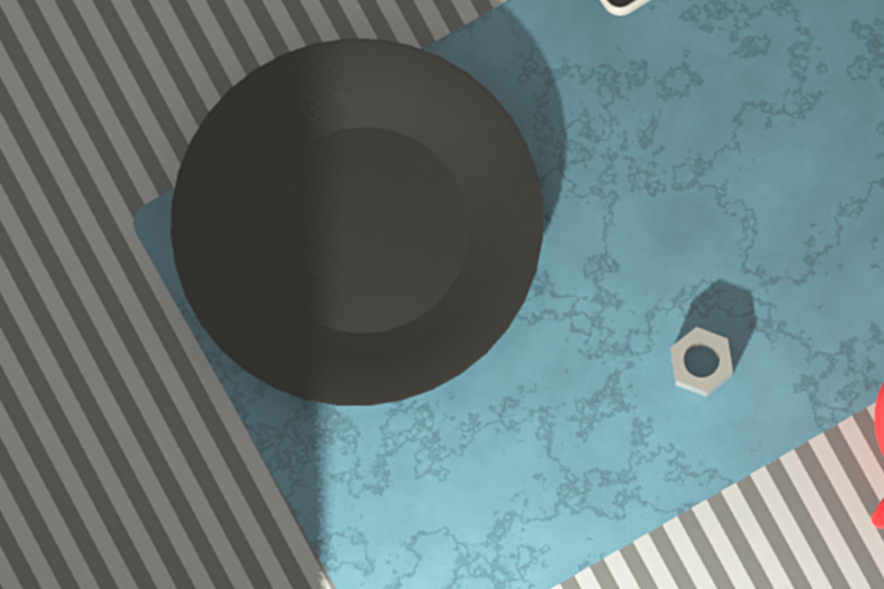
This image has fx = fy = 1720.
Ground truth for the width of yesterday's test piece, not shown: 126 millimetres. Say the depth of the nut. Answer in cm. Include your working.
Actual span ≈ 3.2 cm
Endpoints: (673, 366), (730, 357)
Span in pixels = √((730 - 673)² + (366 - 357)²) = 58 px
Distance = focal length × actual span / span in pixels = 1720 × 3.2 / 58 = 94.9 cm
